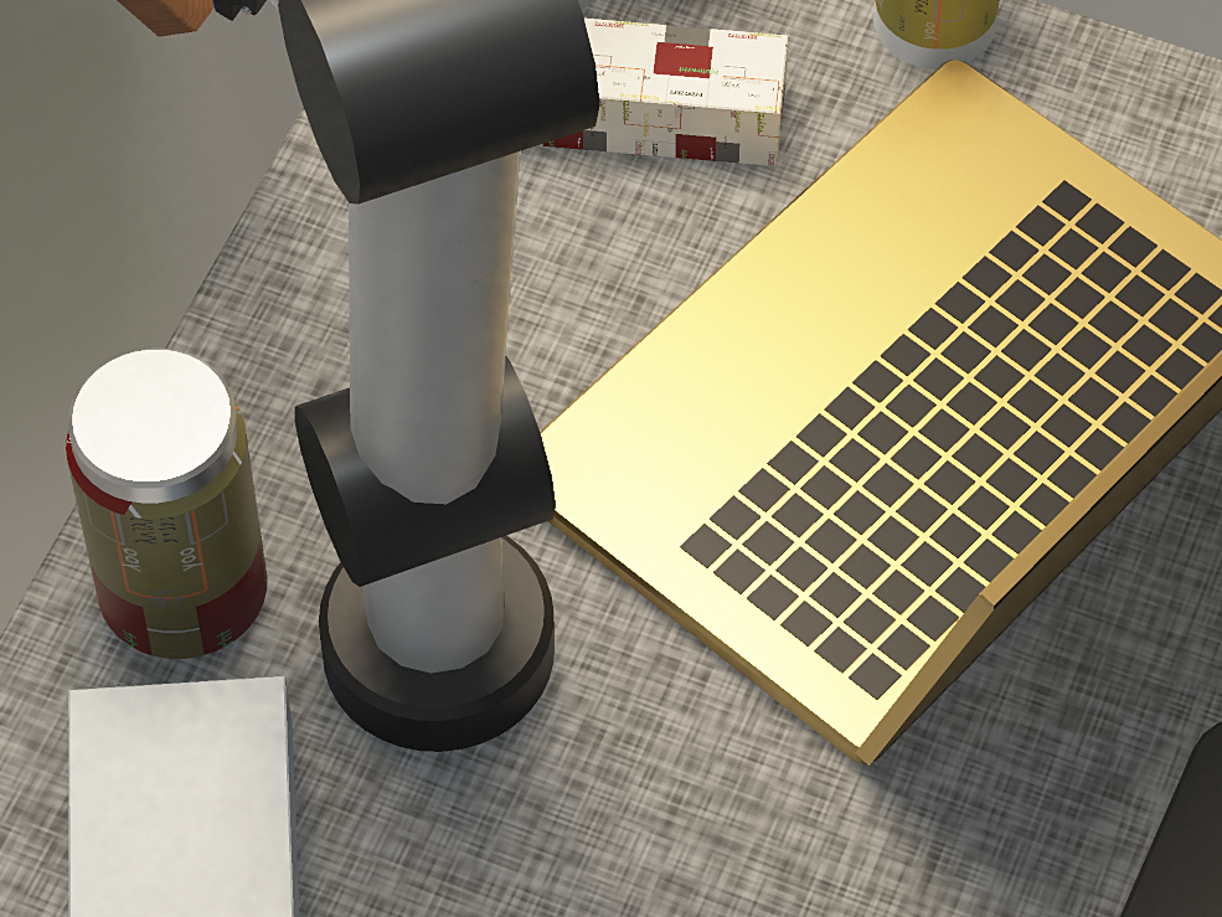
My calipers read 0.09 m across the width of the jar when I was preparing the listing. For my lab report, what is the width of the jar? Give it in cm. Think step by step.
Real size = 9.0 cm, as given
So the width is 9.0 cm.
